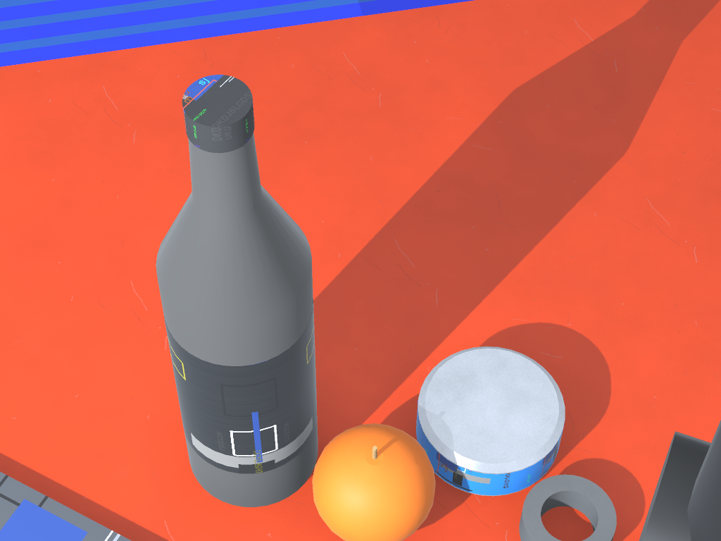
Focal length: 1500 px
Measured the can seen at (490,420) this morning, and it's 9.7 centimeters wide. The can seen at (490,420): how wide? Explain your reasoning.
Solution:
True span = 9.7 cm (from the question)
So the width is 9.7 cm.
